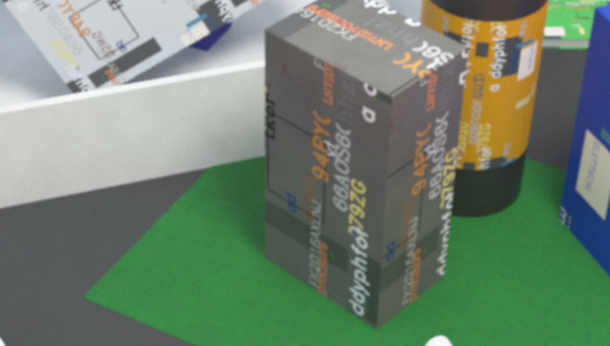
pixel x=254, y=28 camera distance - 108.3 centimeters
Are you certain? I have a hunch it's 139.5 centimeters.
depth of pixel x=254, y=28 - 108.3 centimeters
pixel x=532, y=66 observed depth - 85.9 centimeters
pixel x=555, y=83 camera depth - 103.7 centimeters
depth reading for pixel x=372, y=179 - 77 centimeters
